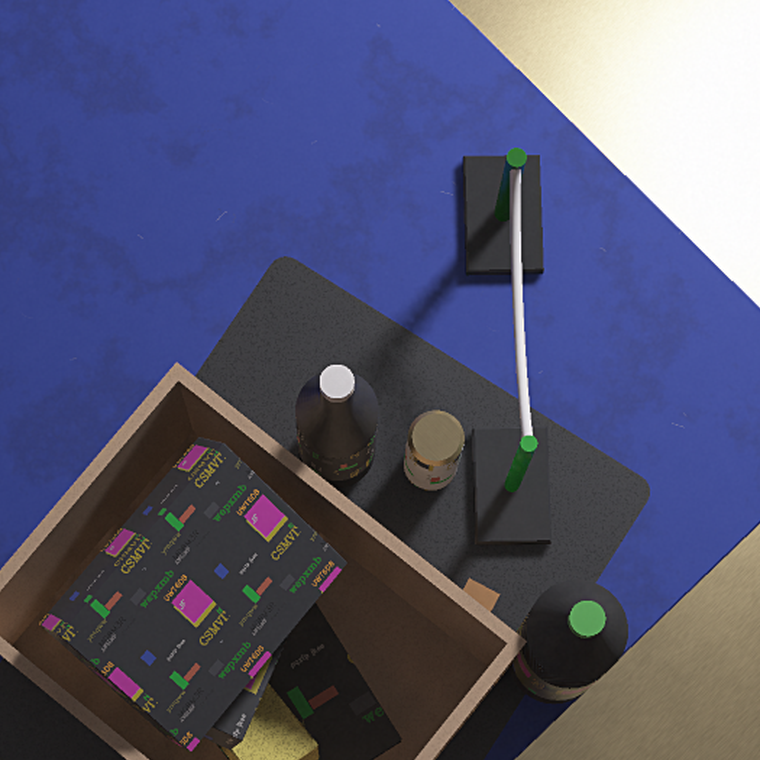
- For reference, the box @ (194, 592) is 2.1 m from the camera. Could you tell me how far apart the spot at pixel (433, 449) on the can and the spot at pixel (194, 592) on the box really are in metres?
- 0.3 m.
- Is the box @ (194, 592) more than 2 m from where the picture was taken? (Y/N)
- Y.
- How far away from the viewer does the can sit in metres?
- 2.3 m.
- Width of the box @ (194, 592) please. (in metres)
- 0.2 m.
